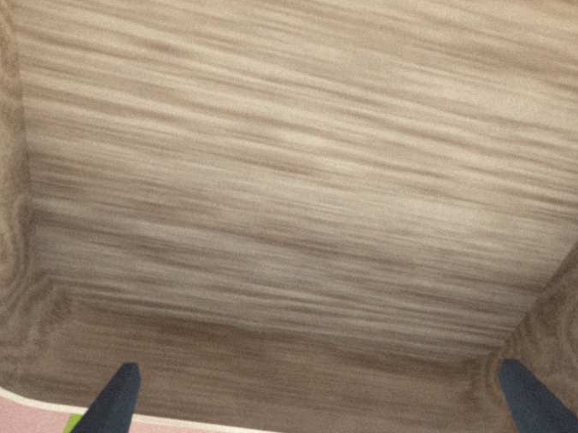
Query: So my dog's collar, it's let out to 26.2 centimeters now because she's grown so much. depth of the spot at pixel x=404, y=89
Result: 15.6 centimeters
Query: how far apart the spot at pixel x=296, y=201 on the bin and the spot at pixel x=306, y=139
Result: 2.8 centimeters
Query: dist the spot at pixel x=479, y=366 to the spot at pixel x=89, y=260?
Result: 19.9 centimeters
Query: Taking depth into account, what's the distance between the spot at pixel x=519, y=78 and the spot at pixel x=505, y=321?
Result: 12.2 centimeters
